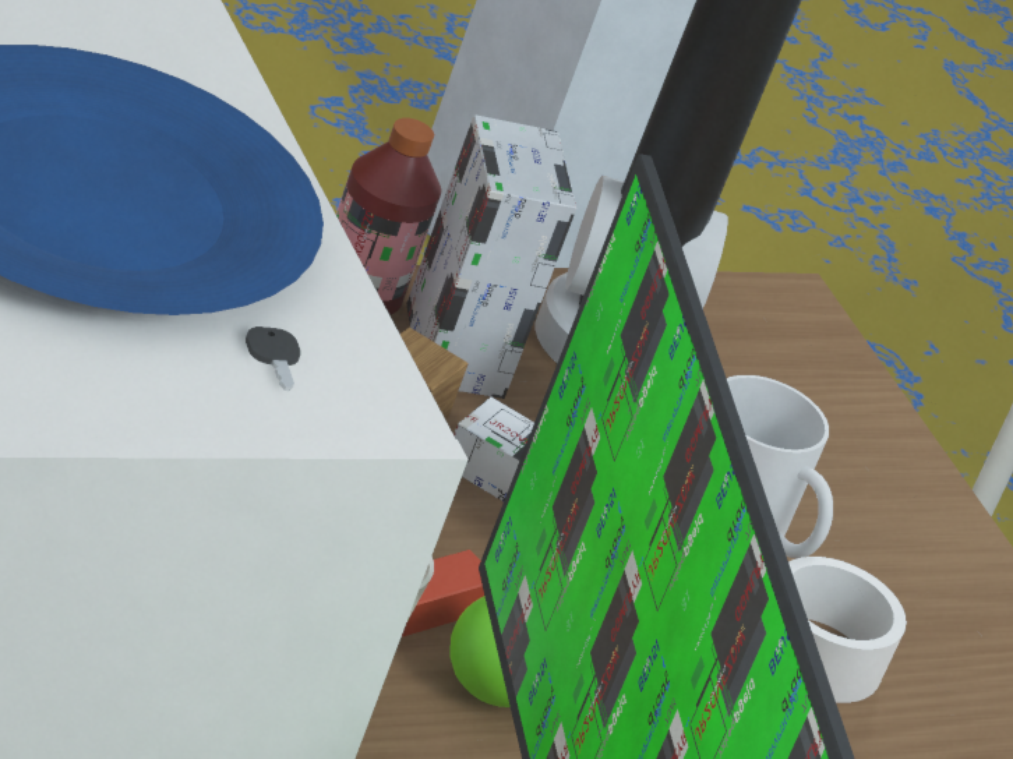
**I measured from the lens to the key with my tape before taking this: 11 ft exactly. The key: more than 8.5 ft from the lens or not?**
yes

